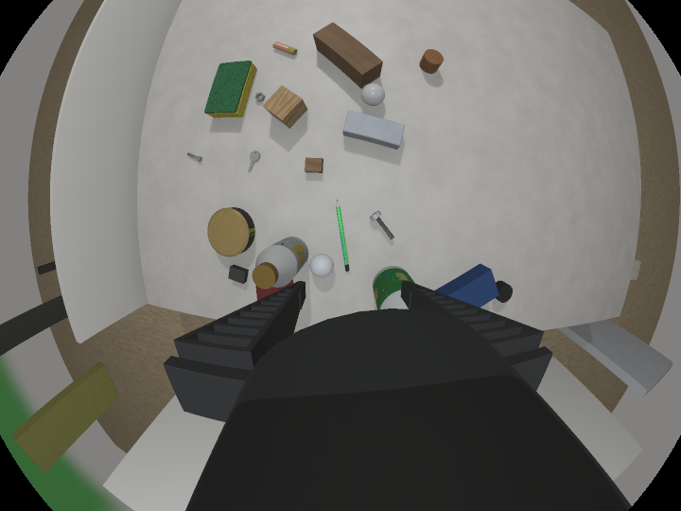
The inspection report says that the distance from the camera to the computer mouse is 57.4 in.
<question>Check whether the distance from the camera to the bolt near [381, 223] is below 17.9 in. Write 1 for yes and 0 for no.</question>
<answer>1</answer>
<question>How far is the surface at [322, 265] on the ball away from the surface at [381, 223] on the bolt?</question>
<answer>roughly 4.6 in</answer>
